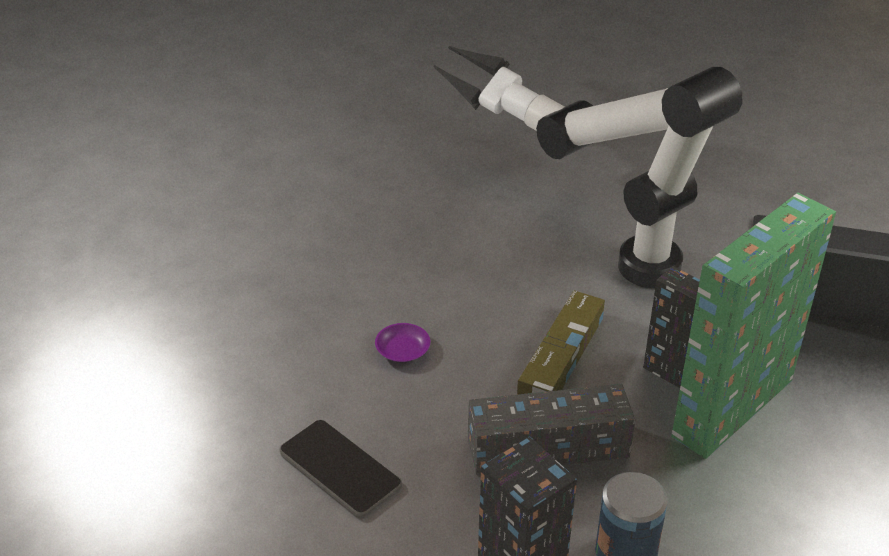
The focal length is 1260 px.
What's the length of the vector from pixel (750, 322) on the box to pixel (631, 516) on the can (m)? 0.28 meters or so.
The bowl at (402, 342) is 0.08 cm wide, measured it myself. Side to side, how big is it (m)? That 0.08 cm doesn't fit this picture. I'd estimate 0.08 meters.
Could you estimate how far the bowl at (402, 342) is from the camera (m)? Maybe 1.78 meters.
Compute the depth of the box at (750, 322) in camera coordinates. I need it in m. 1.51 meters.
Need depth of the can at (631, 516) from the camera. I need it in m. Its depth is about 1.42 meters.
